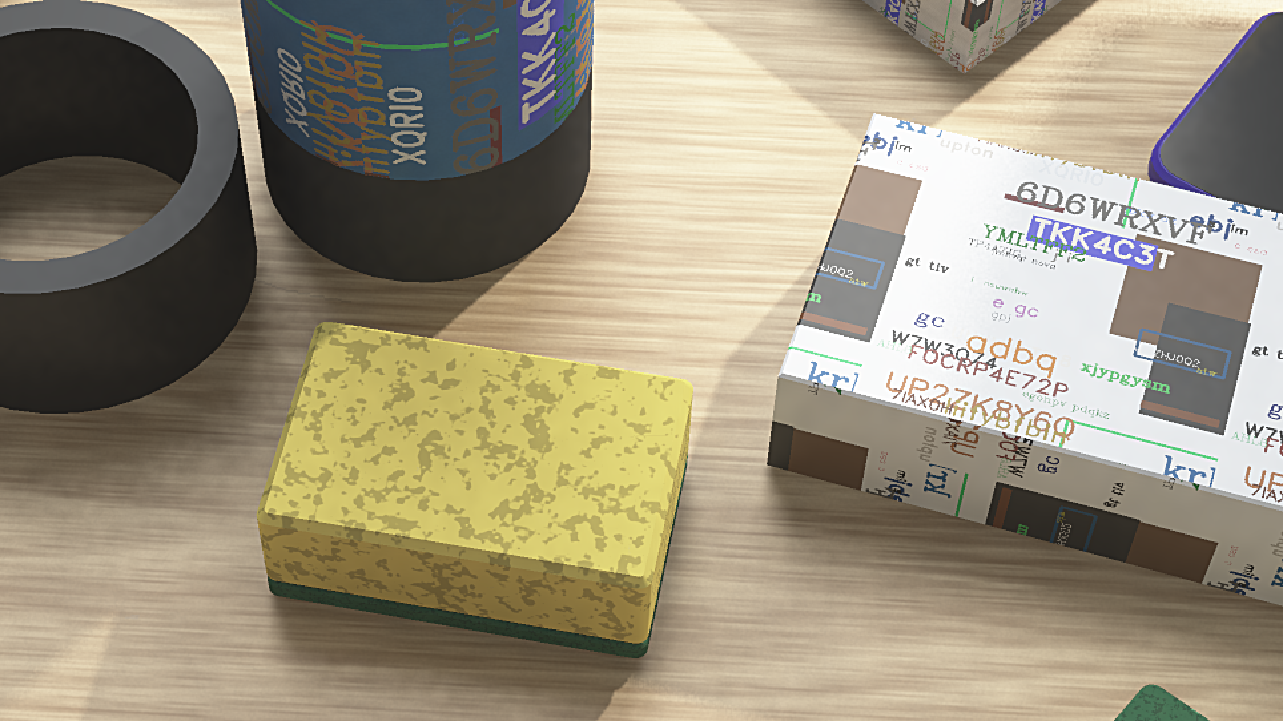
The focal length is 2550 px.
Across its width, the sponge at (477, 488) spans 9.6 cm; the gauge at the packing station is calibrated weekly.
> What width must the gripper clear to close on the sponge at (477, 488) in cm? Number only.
9.6
